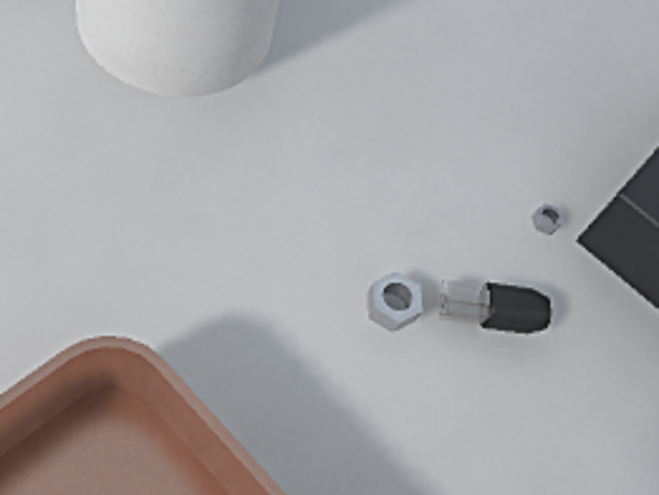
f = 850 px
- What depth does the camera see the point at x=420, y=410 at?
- 266 millimetres
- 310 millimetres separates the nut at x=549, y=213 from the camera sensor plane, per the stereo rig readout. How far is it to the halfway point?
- 155 millimetres
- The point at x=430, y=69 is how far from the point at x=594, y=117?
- 70 millimetres
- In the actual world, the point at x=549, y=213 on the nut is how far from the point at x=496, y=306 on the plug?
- 56 millimetres
